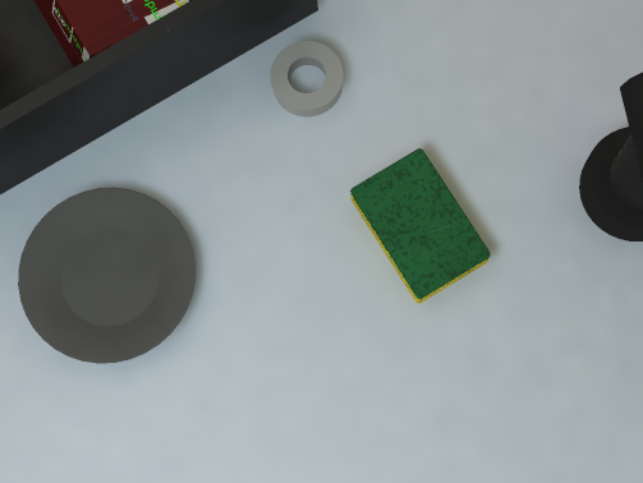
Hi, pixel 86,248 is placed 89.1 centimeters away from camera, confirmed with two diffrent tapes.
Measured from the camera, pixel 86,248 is 89.1 centimeters away.
